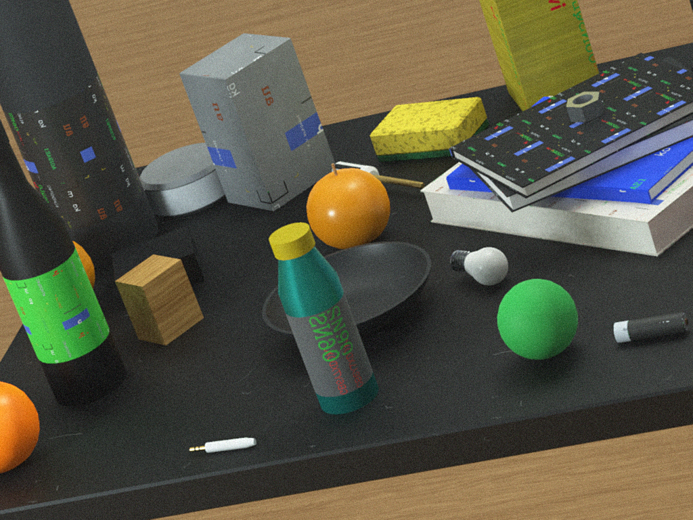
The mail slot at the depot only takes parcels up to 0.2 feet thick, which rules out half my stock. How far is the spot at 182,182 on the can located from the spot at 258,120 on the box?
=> 0.3 feet
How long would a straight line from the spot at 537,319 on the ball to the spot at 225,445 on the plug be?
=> 0.8 feet
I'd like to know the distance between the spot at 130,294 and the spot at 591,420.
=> 1.5 feet
